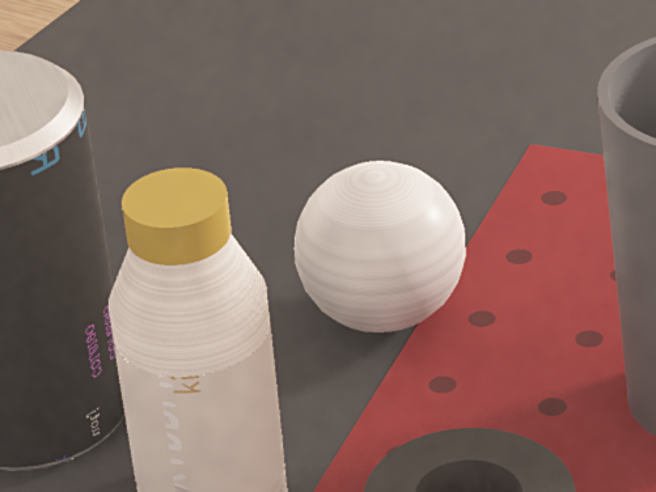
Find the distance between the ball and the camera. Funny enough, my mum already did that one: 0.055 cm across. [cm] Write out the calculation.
0.055 cm can't be right, so I'll go by the picture.
Actual size ≈ 5.5 cm
Edge pixels: (295, 246), (464, 246)
Size in pixels = 464 - 295 = 169 px
Focal length ≈ 2370 px
Depth = focal length * actual size / size in pixels = 2370 * 5.5 / 169 = 77.1 cm
